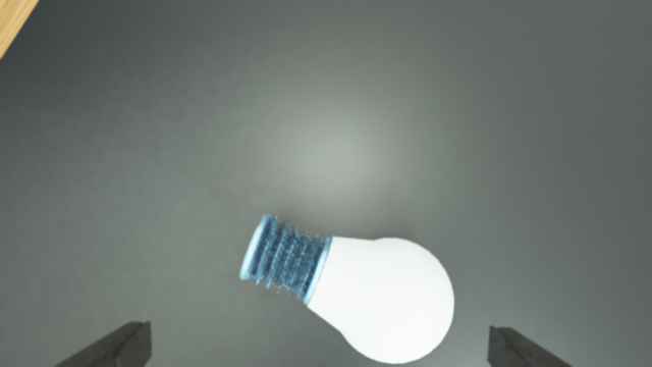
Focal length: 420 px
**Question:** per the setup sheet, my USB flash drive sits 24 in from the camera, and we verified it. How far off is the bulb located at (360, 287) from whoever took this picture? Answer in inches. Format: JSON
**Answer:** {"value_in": 5}

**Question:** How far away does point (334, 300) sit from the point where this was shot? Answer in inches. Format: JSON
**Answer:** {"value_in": 5}

